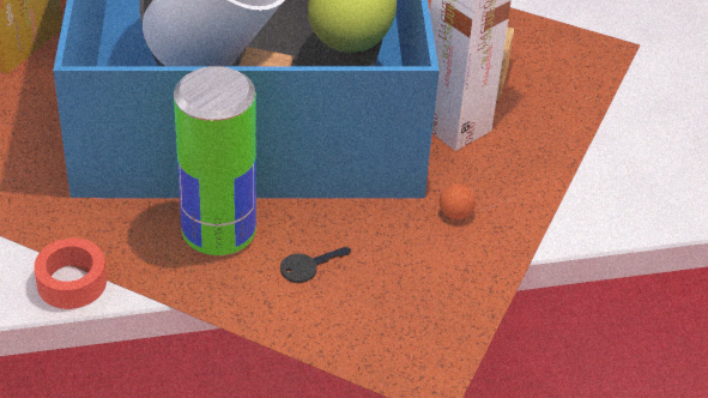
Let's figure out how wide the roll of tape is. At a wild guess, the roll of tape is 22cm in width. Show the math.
Distance ~ 88.0 cm
Opposite edges: (37, 279), (104, 267)
Size in pixels = sqrt((104 - 37)**2 + (279 - 267)**2) = 68 px
Focal length ~ 1310 px
True size = distance * size in pixels / focal length = 88.0 * 68 / 1310 = 4.6 cm
